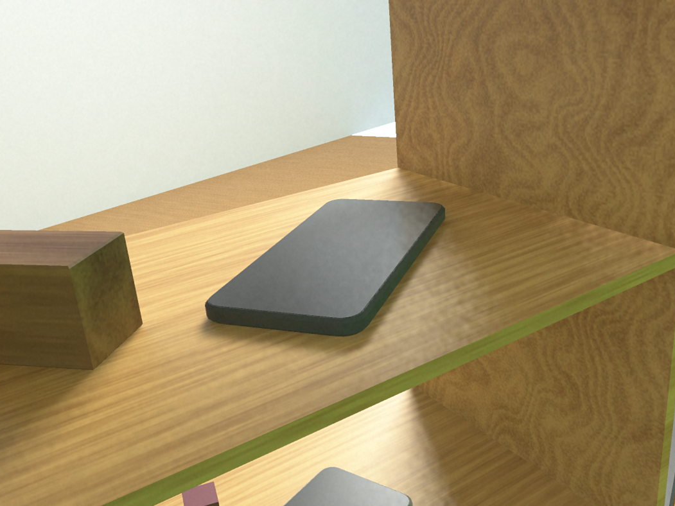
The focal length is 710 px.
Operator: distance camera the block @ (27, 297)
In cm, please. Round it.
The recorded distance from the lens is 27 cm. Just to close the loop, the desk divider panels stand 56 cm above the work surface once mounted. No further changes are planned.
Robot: 27 cm
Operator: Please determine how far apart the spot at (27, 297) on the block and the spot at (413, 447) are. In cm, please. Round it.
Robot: 31 cm
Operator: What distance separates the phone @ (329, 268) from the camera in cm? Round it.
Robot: 33 cm
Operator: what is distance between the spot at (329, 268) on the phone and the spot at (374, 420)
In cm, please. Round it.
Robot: 24 cm
